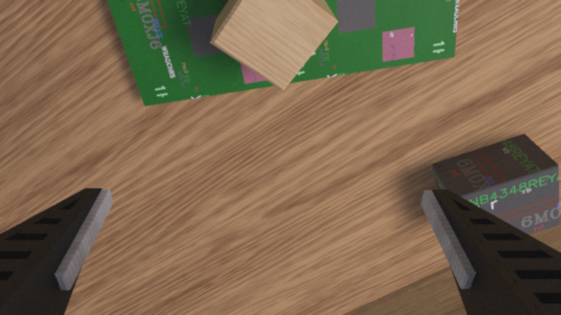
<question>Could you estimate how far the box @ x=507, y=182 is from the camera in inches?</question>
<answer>9.8 inches</answer>
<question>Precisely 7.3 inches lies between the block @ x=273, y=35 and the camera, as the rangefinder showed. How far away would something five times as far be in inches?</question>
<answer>36.5 inches</answer>
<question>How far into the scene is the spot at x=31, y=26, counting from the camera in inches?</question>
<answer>8.9 inches</answer>
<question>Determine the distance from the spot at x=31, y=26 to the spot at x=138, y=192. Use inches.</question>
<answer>4.6 inches</answer>
